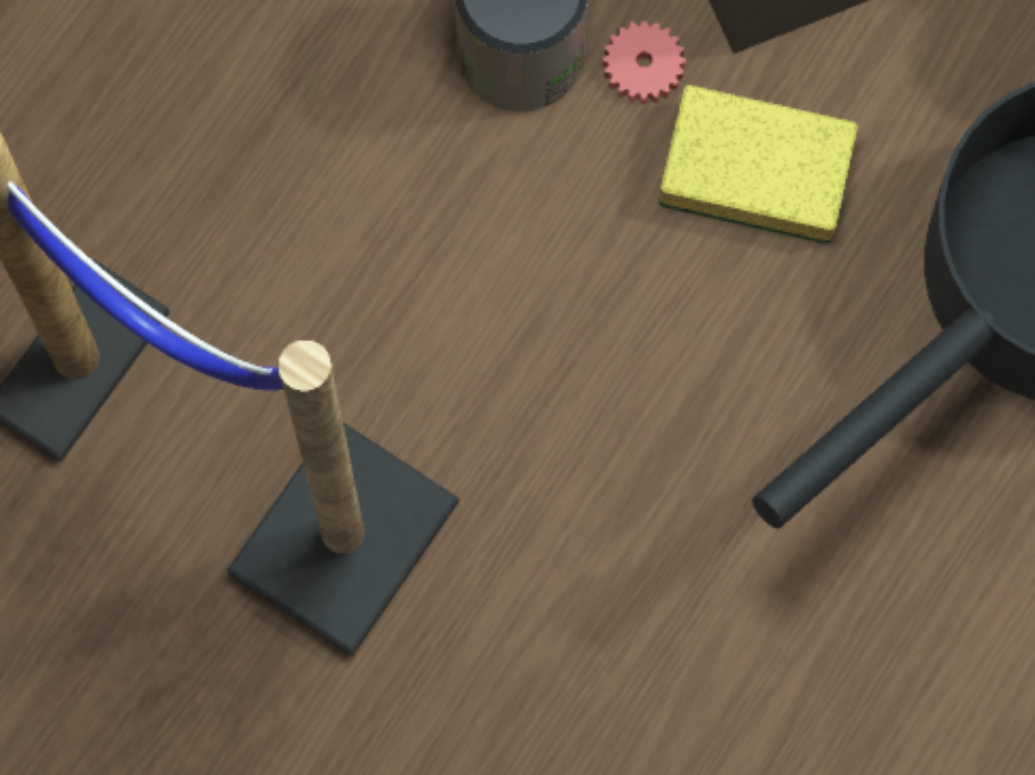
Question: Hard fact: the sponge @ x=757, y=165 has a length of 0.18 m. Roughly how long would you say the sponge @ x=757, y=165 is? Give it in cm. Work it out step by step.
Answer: Real size = 18.0 cm, as given
There's nothing to calculate: the length is 18.0 cm.
